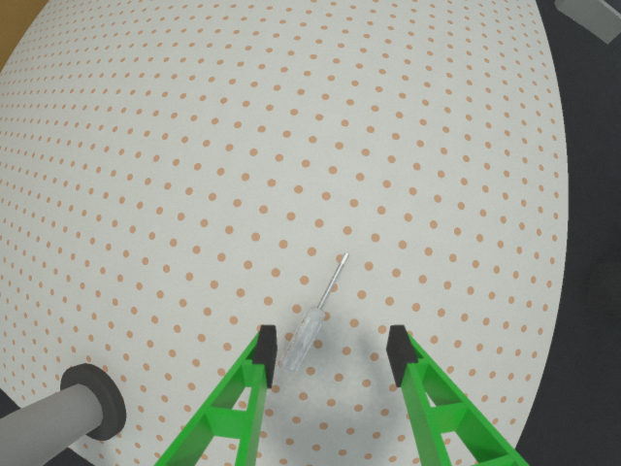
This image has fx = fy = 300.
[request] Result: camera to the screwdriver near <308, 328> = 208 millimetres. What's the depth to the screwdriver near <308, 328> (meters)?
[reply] The answer is 0.208 m.
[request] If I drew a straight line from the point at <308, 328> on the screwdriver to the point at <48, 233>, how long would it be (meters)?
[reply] I get 0.288 m.
